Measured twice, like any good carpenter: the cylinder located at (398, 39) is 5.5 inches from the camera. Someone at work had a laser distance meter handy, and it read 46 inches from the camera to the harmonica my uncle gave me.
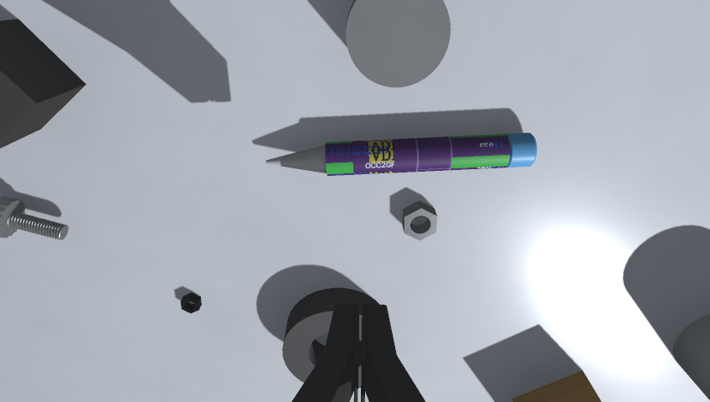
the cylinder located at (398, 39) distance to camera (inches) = 5.5
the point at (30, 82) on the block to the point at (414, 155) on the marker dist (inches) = 5.3
